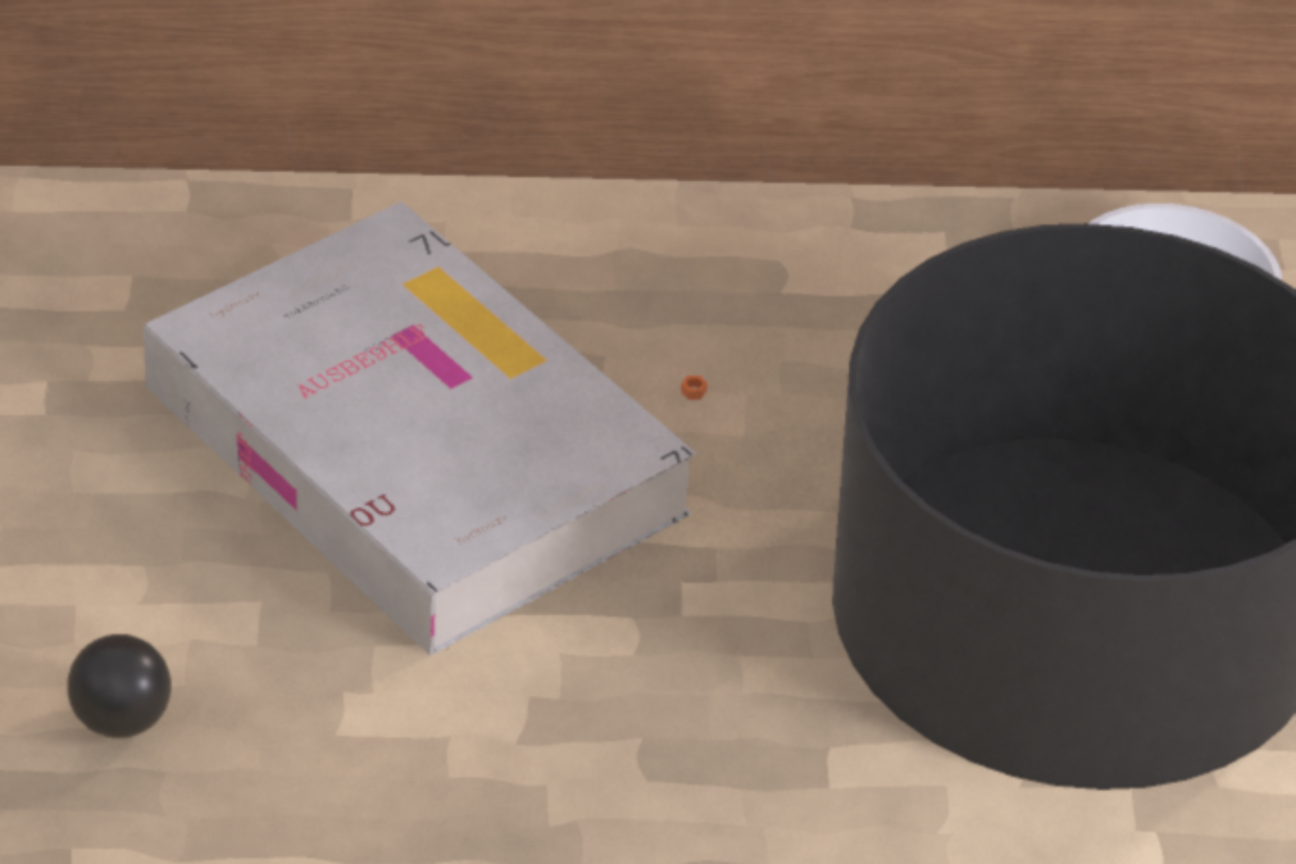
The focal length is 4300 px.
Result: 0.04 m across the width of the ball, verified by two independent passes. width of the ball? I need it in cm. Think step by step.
Actual size ~ 4.0 cm, as given
There's nothing to calculate: the width is 4.0 cm.
